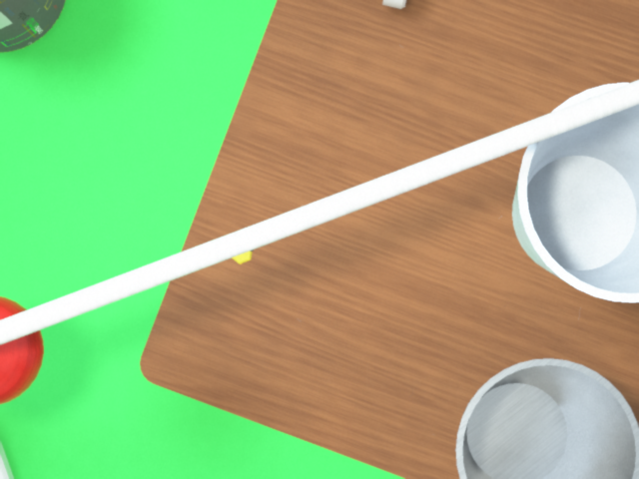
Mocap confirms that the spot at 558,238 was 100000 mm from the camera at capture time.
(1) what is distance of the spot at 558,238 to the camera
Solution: That 100000 mm doesn't fit this picture. I'd estimate 484 mm.
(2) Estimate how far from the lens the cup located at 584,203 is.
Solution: ~486 mm
